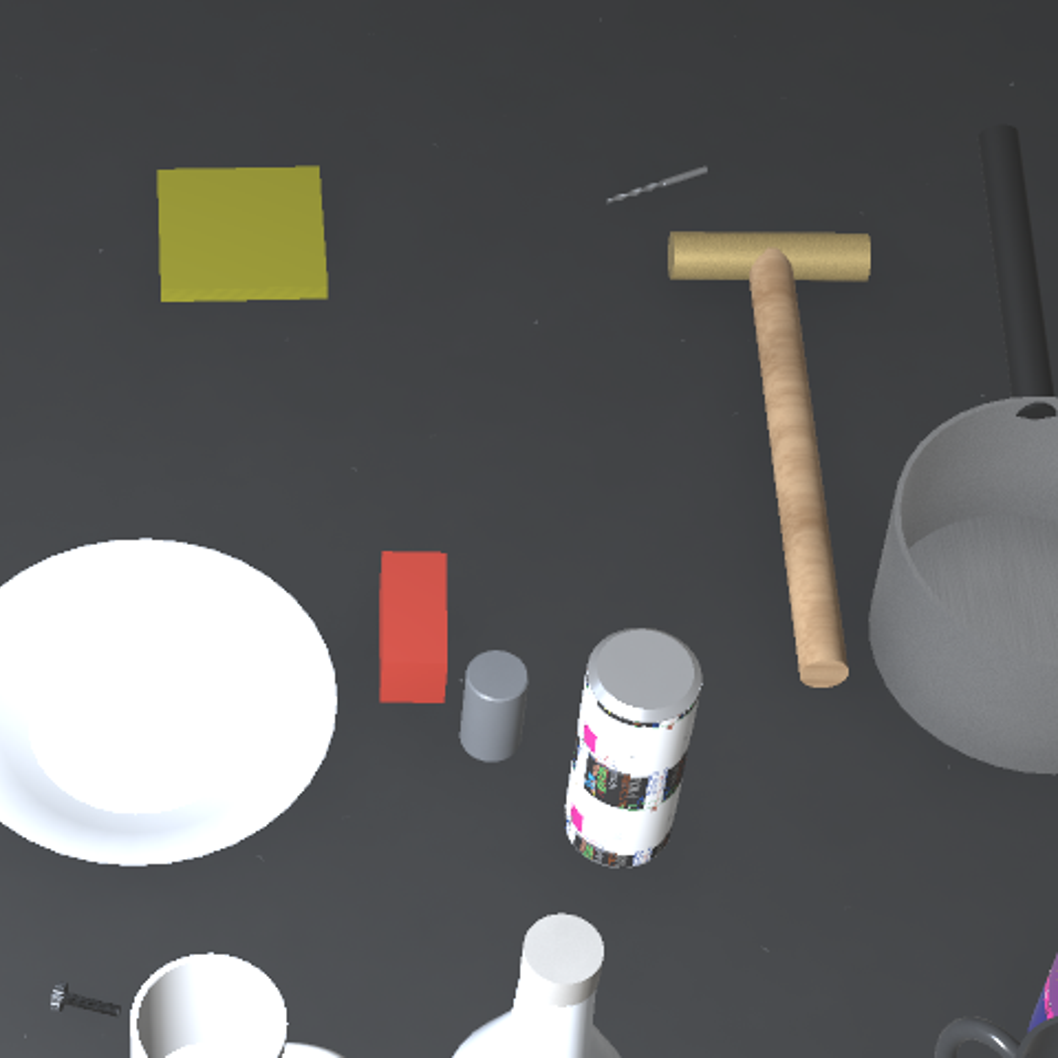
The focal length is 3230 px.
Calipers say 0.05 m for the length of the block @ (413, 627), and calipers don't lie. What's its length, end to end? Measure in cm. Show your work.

Physical size ~ 5.0 cm (as stated)
Answer: 5.0 cm
